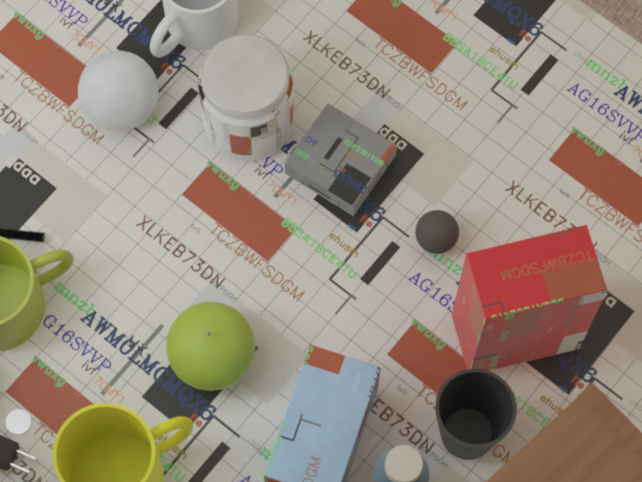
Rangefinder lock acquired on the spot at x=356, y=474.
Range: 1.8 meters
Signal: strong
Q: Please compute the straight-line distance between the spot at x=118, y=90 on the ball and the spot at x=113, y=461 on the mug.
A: Approximately 0.35 meters.
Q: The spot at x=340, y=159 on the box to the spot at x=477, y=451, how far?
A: Approximately 0.33 meters.
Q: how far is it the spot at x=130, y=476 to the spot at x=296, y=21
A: Approximately 0.49 meters.
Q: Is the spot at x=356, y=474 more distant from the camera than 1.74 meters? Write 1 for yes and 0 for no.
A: 1
